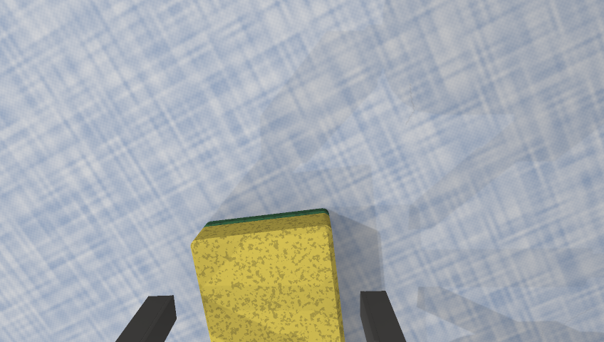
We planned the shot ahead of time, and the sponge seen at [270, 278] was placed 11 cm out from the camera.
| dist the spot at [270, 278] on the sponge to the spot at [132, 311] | 6.3 cm |
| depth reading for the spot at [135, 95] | 11.7 cm |
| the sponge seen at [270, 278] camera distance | 11 cm |
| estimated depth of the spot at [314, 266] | 10.9 cm |
